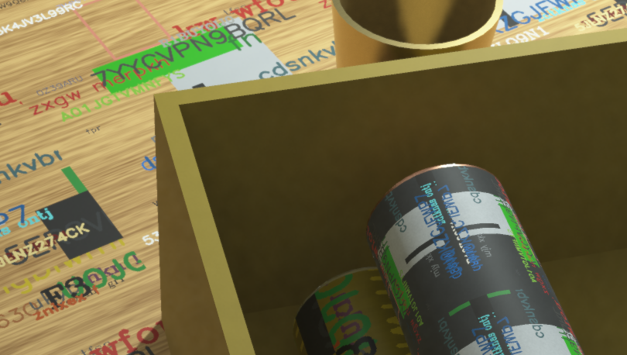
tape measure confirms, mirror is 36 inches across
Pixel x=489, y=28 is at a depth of 25 inches.
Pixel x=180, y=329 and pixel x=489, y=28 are 6.9 inches apart.
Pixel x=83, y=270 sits 25.8 inches from the camera.
